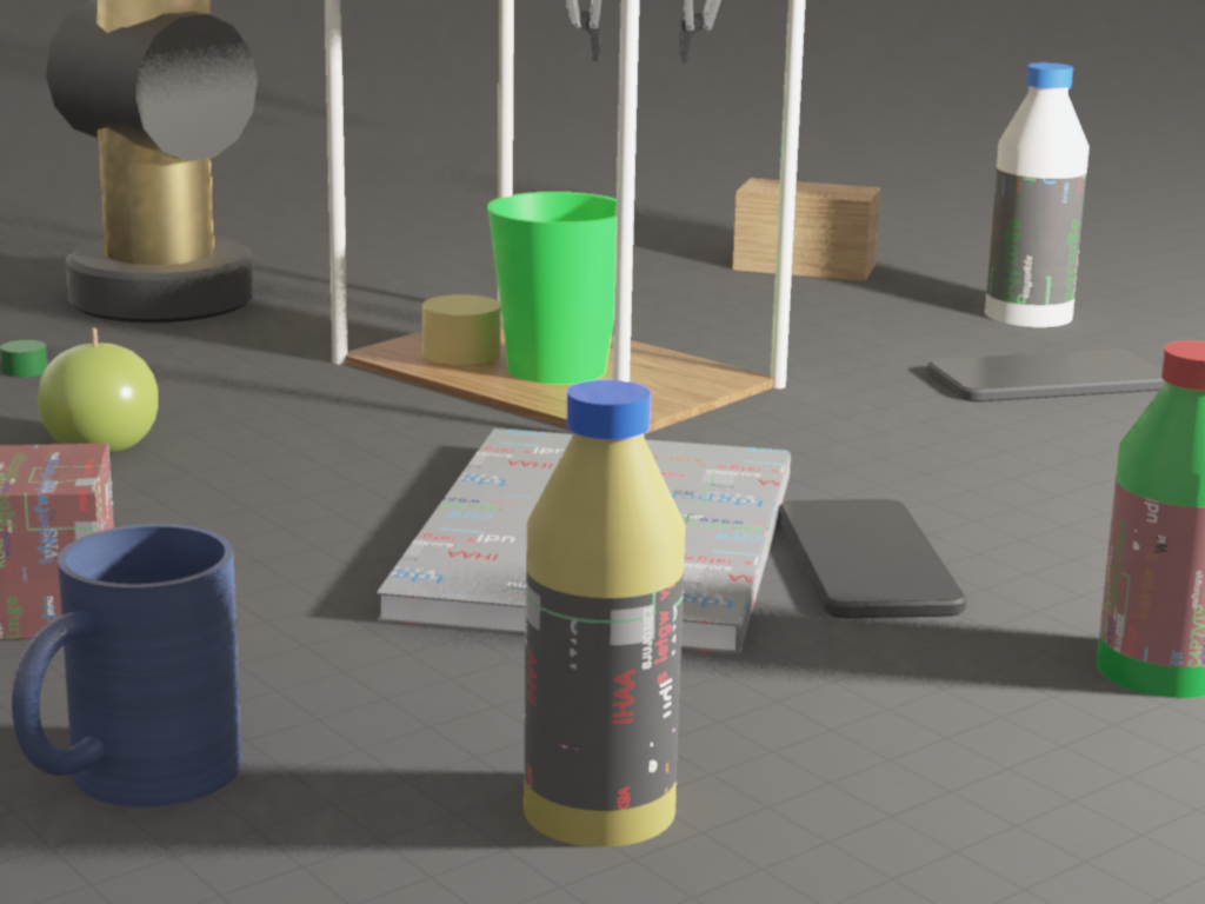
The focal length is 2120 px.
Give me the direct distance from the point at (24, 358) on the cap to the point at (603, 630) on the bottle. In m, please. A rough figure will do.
0.68 metres
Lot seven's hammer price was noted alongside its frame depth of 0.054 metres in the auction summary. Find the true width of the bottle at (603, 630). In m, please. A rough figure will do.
0.06 metres
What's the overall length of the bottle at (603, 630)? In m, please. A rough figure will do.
0.17 metres
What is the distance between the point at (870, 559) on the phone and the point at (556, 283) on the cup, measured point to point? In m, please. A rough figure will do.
0.33 metres
